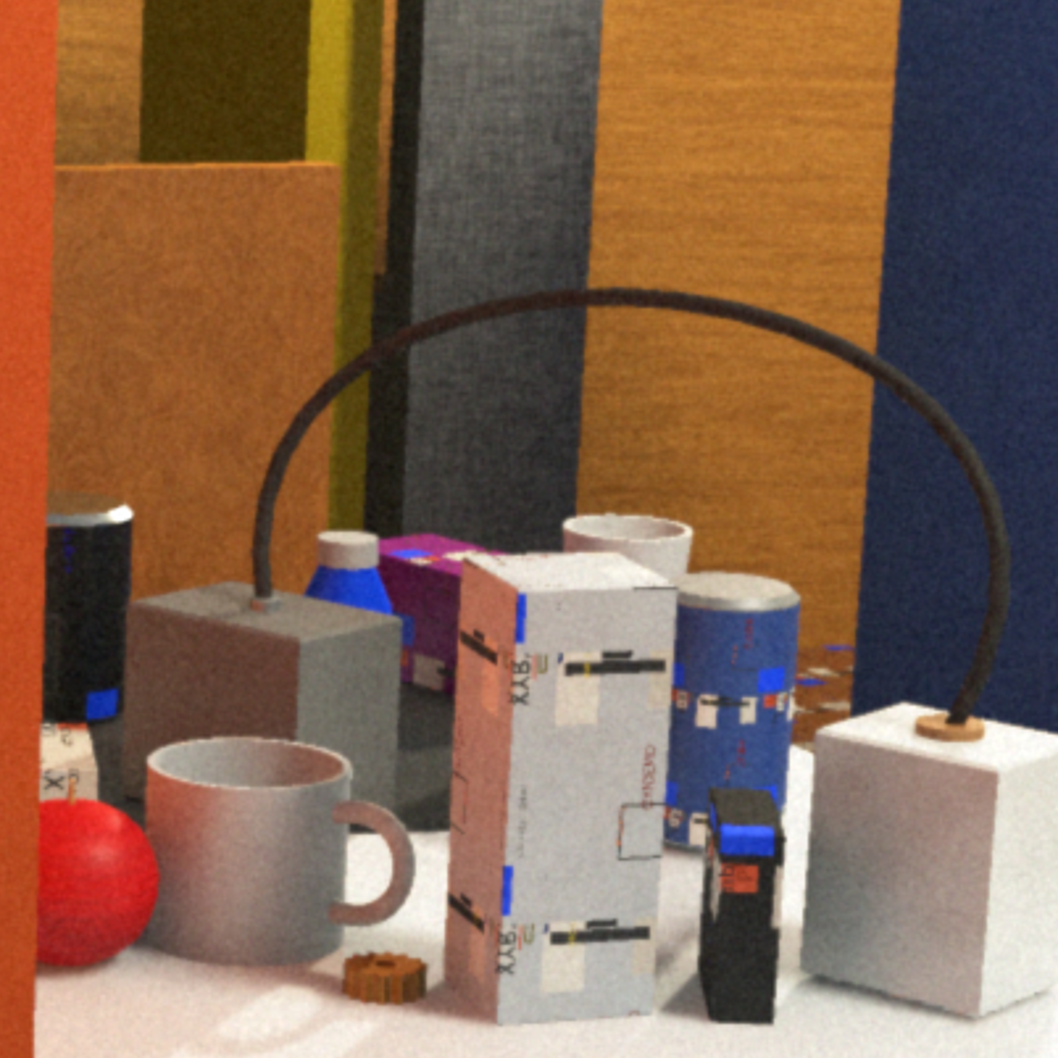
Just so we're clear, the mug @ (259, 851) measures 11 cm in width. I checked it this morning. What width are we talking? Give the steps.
Physical size ≈ 11.0 cm, as given
There's nothing to calculate: the width is 11.0 cm.
